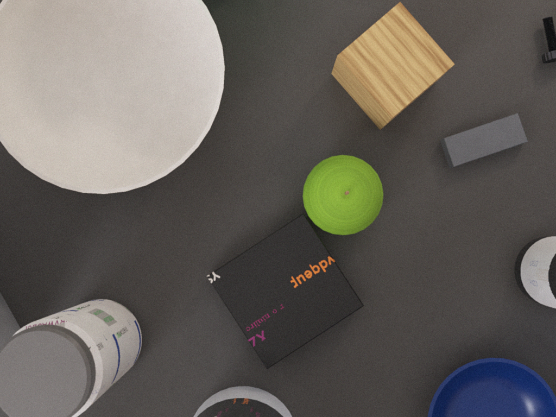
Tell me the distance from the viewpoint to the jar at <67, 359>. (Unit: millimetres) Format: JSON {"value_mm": 421}
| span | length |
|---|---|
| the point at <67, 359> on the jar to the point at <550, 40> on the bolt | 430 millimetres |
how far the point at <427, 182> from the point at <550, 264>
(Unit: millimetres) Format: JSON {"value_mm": 119}
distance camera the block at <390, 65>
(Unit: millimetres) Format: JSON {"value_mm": 516}
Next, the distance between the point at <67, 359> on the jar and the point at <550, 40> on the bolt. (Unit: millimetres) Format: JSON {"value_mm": 430}
